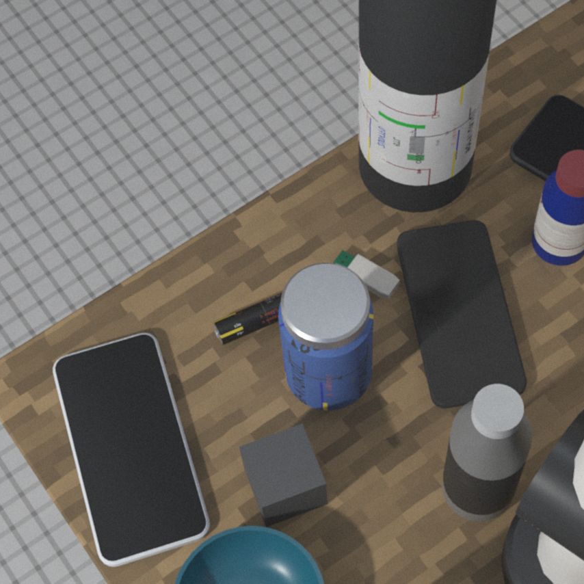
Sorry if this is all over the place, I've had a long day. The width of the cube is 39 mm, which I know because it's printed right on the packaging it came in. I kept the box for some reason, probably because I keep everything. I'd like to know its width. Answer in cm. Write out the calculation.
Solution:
True size = 3.9 cm (as stated)
There's nothing to calculate: the width is 3.9 cm.
